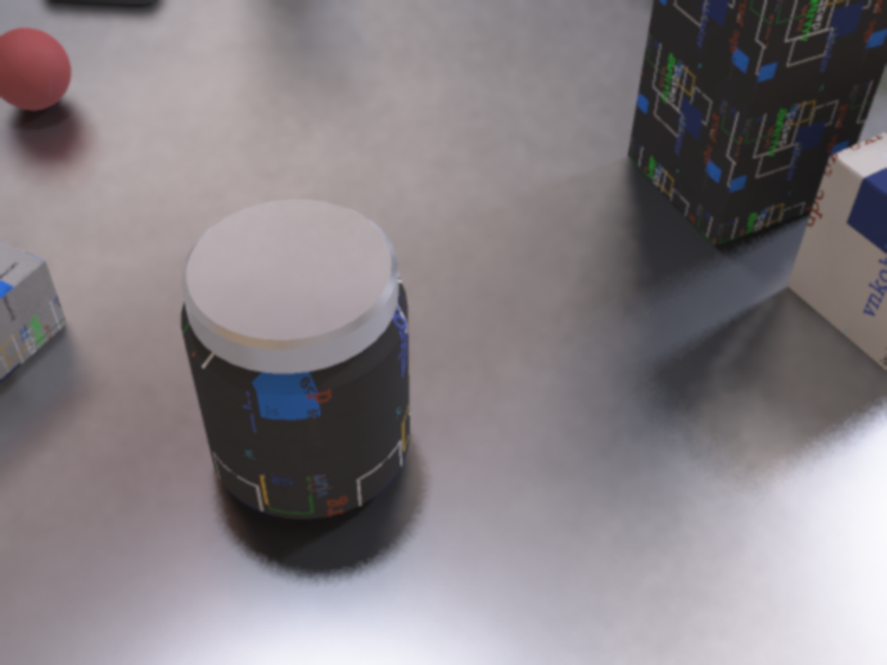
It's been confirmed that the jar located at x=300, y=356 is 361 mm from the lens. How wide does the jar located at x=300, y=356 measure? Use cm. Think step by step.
Depth ≈ 36.1 cm (given)
Edges: (194, 382), (408, 334)
Size in the image = √((408 − 194)² + (382 − 334)²) = 219 px
Focal length ≈ 1110 px
Real size = depth × size in the image ÷ focal length = 36.1 × 219 ÷ 1110 = 7.1 cm
